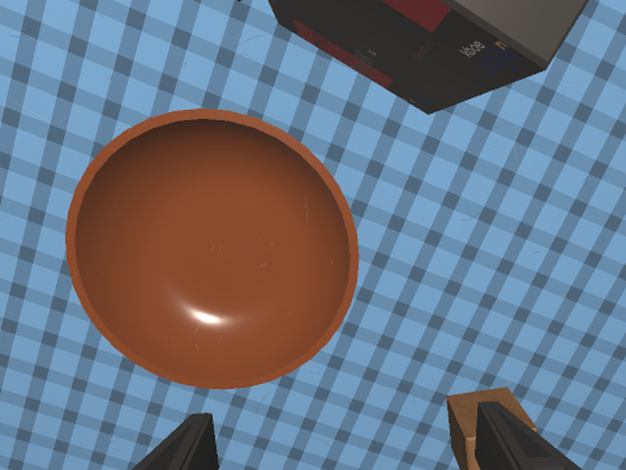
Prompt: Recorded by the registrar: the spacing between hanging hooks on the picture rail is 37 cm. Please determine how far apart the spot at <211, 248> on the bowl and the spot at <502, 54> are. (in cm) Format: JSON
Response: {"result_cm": 11.7}

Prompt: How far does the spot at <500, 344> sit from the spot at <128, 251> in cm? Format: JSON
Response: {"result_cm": 15}

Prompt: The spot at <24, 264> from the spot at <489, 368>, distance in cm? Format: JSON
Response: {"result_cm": 19.1}

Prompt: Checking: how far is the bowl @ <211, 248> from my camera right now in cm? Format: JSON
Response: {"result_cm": 14.9}

